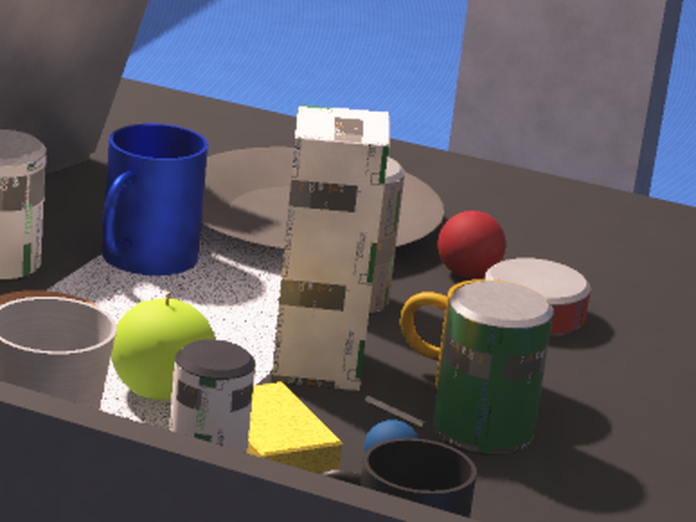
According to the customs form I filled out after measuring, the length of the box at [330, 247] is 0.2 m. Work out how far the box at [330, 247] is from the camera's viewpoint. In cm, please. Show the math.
Physical span ~ 20.0 cm, as given
Edge pixels: (317, 386), (345, 110)
Span in the image = sqrt((345 - 317)**2 + (386 - 110)**2) = 277 px
Focal length ~ 2370 px
Distance from the camera = focal length * physical span / span in the image = 2370 * 20.0 / 277 = 171.1 cm
